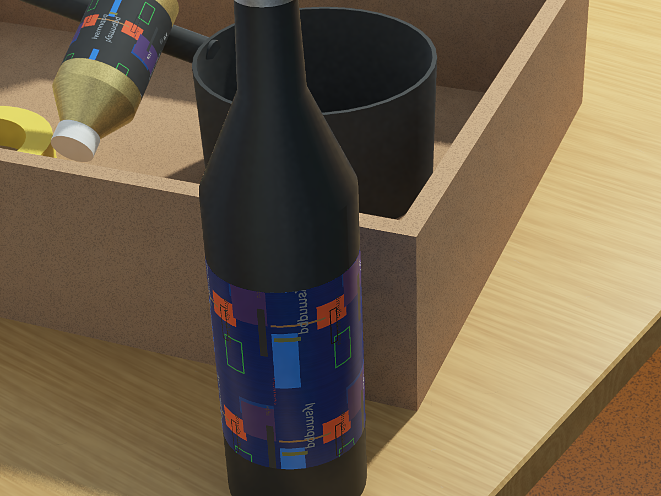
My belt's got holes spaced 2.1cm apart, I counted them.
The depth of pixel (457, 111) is 112.7cm.
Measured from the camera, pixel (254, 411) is 71.9cm away.
